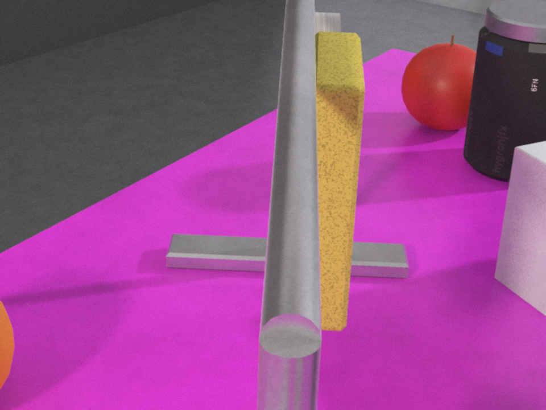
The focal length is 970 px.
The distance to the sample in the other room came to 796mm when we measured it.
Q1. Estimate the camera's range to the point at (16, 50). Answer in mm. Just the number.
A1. 3549

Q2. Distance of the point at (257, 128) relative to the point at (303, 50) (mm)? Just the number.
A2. 546

